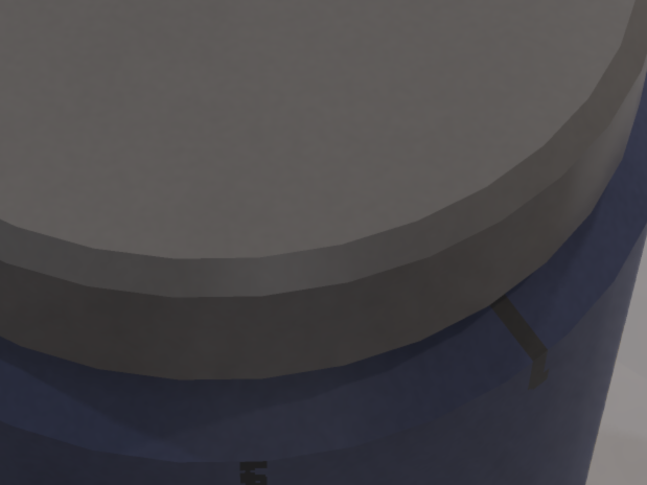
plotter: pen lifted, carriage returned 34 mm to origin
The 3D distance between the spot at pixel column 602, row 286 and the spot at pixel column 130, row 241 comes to 44 mm.
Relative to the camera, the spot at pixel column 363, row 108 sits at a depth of 155 mm.
